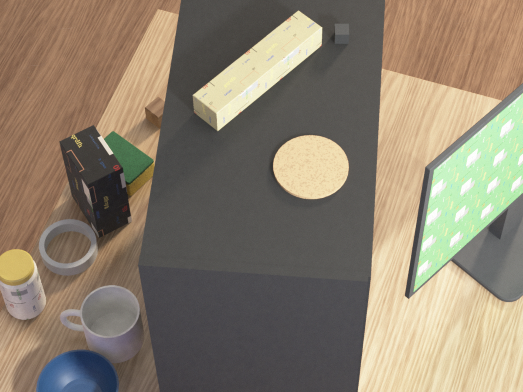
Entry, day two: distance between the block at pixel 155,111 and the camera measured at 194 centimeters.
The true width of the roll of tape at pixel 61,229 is 8 centimeters.
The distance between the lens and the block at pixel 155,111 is 194 centimeters.
